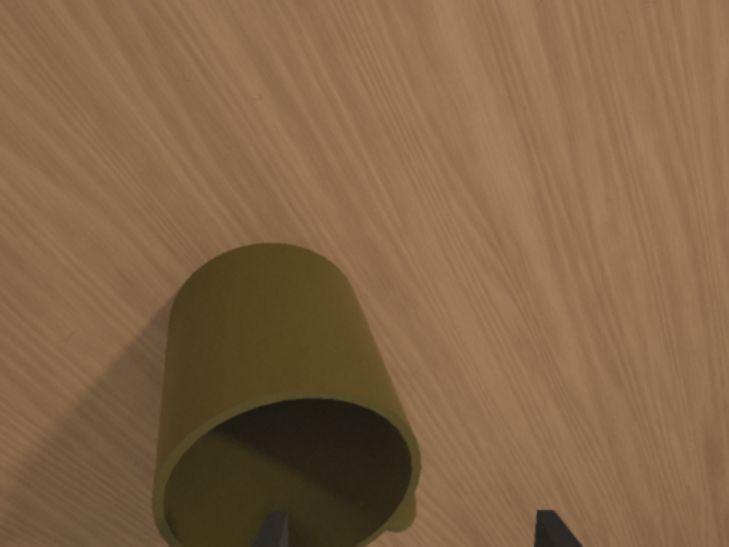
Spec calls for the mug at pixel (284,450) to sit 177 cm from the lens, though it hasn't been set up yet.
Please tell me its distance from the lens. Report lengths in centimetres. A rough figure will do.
23
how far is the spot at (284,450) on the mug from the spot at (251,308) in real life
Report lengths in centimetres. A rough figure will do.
8
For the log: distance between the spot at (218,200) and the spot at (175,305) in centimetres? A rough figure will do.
4
